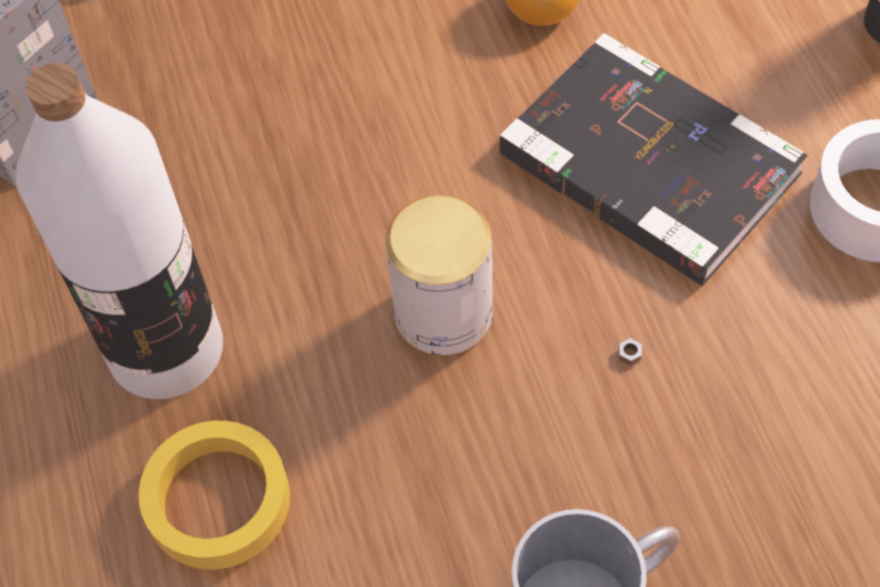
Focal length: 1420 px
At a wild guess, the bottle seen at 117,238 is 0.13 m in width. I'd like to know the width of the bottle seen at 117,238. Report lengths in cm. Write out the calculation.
Depth ~ 90.1 cm
Edges: (53, 260), (174, 199)
Span in the image = sqrt((174 - 53)**2 + (260 - 199)**2) = 136 px
True span = depth * span in the image / focal length = 90.1 * 136 / 1420 = 8.6 cm
